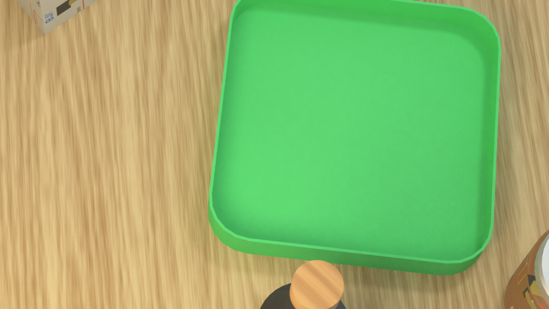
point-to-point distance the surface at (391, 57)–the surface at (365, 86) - 3.3 centimeters.
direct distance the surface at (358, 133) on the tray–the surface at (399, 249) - 9.6 centimeters.
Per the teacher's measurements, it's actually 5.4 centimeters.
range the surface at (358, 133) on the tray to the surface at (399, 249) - 5.4 centimeters.
